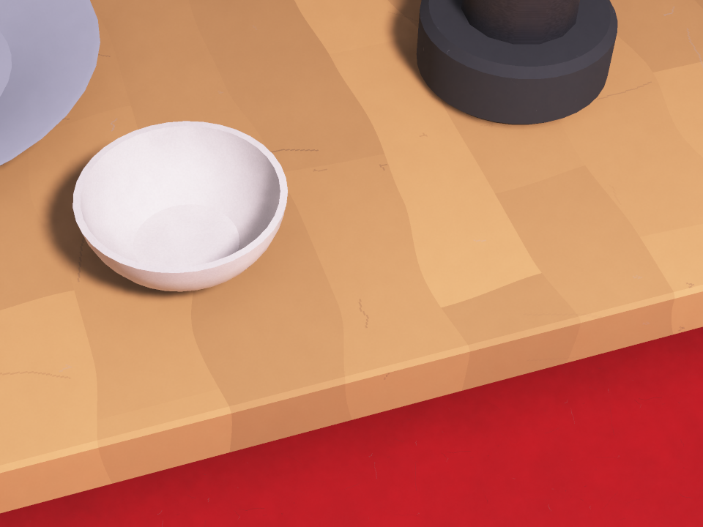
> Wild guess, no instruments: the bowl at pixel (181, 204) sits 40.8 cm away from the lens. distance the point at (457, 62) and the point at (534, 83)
3.6 cm
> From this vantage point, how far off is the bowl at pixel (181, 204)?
55.2 cm
